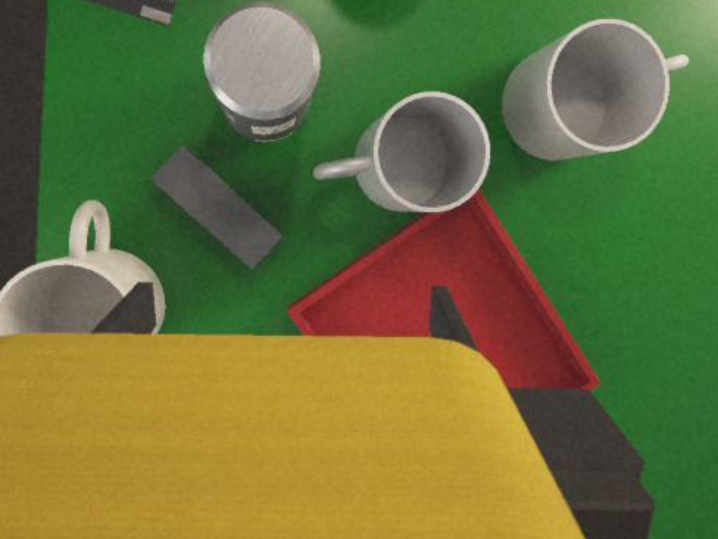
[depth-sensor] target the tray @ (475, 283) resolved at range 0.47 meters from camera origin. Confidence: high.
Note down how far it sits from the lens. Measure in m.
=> That's 0.47 meters.
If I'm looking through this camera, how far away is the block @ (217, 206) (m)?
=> The depth is 0.412 meters.
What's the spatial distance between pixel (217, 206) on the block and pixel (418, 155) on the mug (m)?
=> It comes to 0.161 meters.
